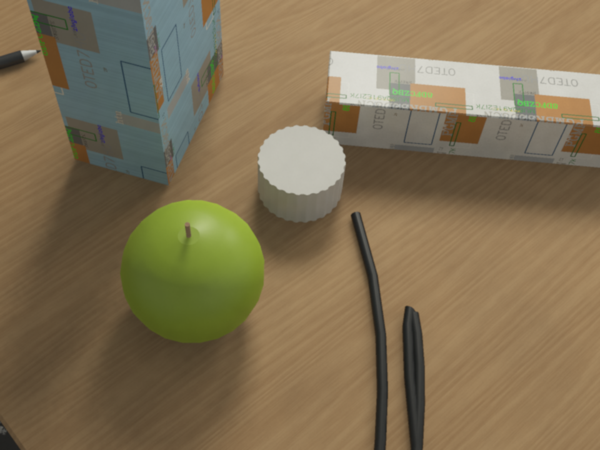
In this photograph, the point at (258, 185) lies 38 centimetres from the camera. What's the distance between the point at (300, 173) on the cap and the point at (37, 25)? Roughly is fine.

It comes to 12 centimetres.

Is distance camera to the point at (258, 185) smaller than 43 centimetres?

Yes

